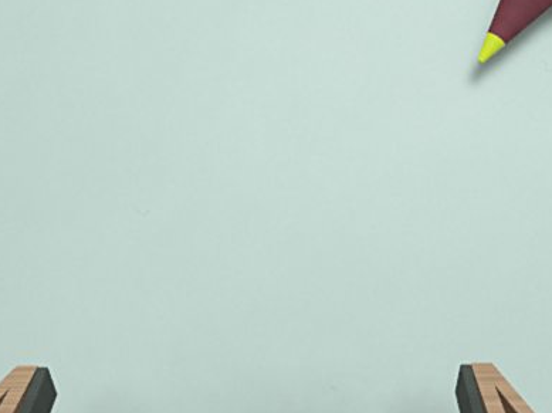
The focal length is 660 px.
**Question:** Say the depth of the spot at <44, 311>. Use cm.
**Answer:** about 20.7cm

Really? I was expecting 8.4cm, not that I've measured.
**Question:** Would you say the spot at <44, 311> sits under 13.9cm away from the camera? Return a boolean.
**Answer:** false

